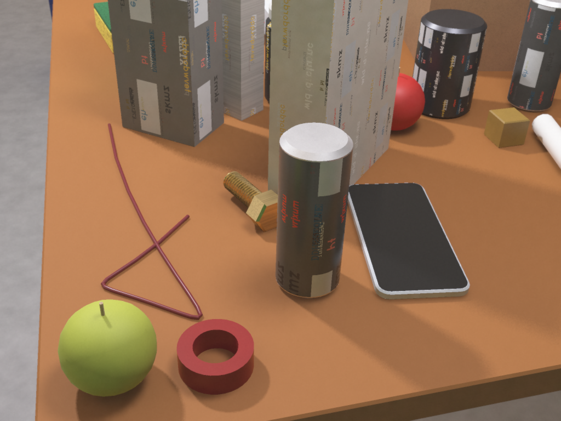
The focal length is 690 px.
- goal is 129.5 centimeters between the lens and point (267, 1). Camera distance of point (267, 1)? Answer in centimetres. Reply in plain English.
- Point (267, 1) has a depth from the camera of 102.2cm.
